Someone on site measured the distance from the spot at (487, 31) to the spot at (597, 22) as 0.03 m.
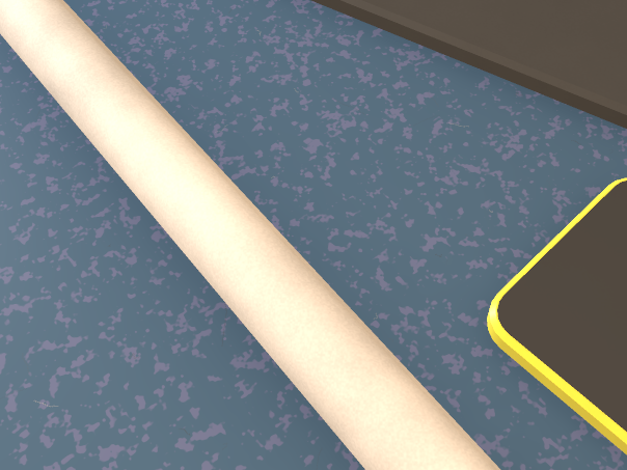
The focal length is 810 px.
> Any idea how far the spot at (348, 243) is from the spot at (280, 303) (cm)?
Around 3.4 centimeters.
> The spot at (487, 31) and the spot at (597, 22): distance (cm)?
3 centimeters.
